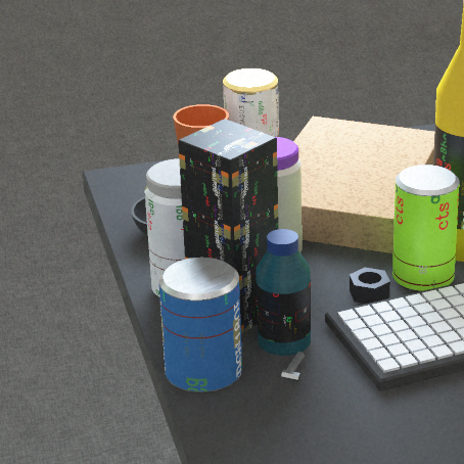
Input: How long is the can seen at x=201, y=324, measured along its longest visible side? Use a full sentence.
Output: The true length of the can seen at x=201, y=324, not its pixel size, is 0.13 m.
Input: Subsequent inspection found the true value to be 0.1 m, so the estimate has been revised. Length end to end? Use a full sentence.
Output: The span of the can seen at x=201, y=324 along its longest direction is 0.1 m.
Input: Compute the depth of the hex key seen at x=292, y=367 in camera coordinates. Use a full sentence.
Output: Measured from the camera, the hex key seen at x=292, y=367 is 1.05 m away.
